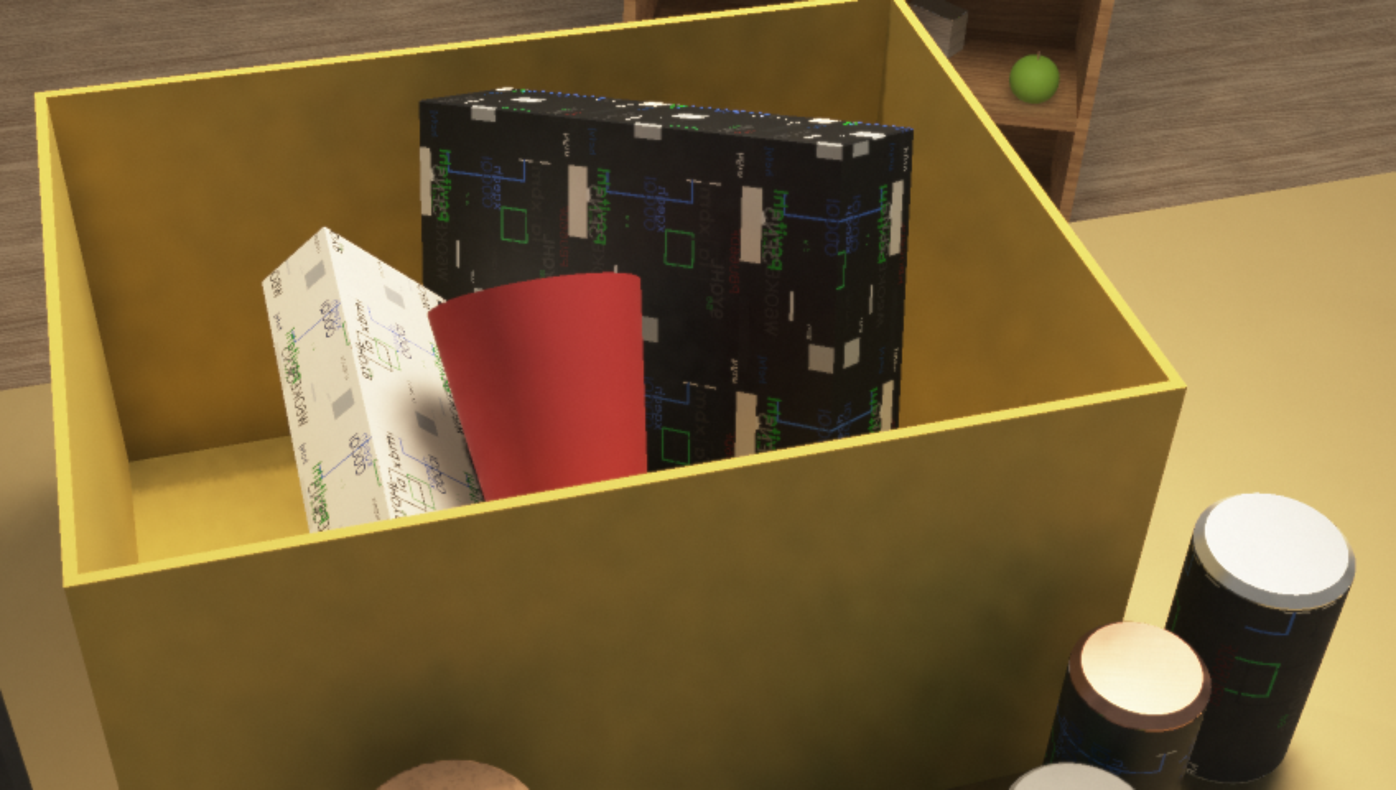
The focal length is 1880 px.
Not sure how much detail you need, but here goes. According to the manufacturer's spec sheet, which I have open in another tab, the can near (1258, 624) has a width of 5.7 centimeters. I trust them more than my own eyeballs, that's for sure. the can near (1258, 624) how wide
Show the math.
Actual span ≈ 5.7 cm, as given
So the width is 5.7 cm.
